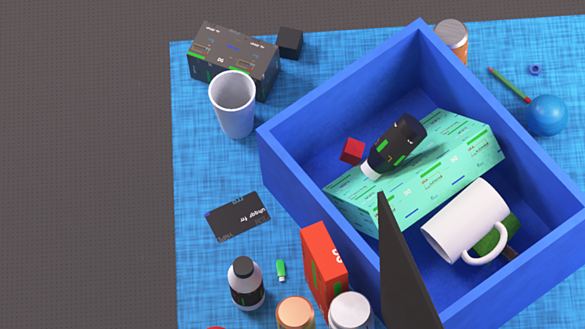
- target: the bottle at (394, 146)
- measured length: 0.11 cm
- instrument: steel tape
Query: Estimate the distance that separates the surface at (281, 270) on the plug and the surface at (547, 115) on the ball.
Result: 0.46 metres or so.
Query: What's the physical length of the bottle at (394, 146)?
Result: It looks closer to 0.11 metres, so I'd double-check that 0.11 cm.
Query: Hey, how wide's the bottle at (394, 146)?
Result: I'd put it at 0.05 metres.
